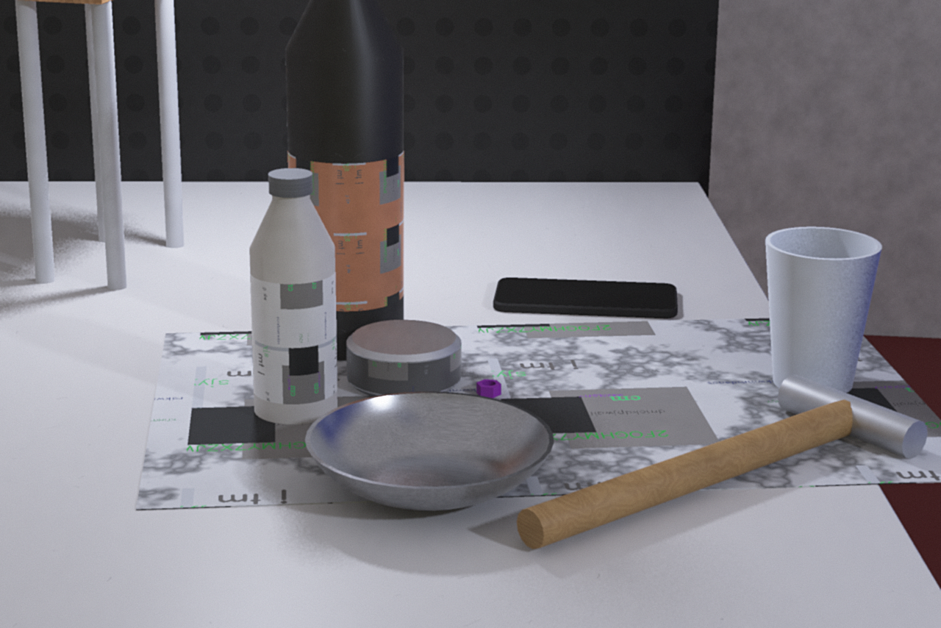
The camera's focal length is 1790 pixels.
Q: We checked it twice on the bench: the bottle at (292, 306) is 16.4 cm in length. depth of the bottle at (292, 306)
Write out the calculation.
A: Actual size ≈ 16.4 cm, as given
Edge pixels: (290, 168), (295, 423)
Size in pixels = sqrt((295 - 290)^2 + (423 - 168)^2) = 255 px
Depth = focal length * actual size / size in pixels = 1790 * 16.4 / 255 = 115.1 cm
